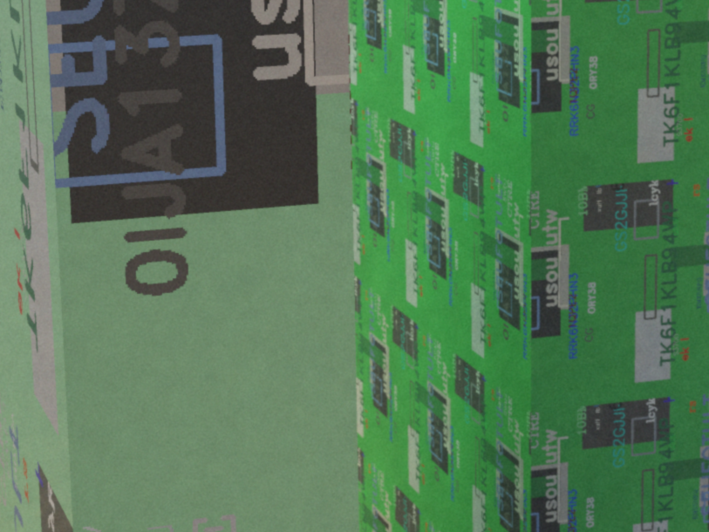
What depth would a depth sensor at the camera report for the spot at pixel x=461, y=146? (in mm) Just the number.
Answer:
541
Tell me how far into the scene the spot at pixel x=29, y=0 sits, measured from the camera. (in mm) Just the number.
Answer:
383
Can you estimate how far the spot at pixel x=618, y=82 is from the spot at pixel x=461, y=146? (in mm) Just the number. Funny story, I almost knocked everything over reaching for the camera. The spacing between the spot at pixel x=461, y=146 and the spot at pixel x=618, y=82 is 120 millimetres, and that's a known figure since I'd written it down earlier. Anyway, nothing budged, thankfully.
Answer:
120
